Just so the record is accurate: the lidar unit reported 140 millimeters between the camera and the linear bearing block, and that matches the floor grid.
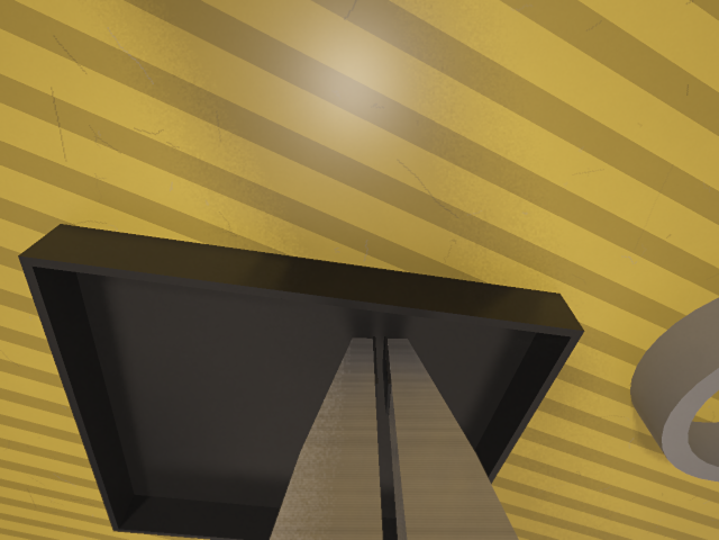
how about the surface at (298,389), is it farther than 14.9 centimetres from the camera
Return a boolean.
true
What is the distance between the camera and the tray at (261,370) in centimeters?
17.9 centimetres
